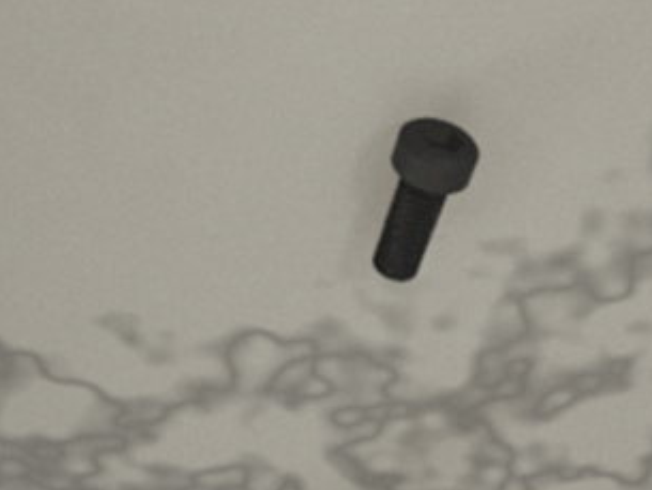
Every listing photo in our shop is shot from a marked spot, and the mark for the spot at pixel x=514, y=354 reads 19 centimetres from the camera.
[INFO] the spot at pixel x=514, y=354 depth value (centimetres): 19
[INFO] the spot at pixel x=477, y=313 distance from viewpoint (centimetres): 18
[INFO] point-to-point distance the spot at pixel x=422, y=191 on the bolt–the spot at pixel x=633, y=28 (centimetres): 5
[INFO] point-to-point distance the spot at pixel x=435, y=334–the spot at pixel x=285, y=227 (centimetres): 4
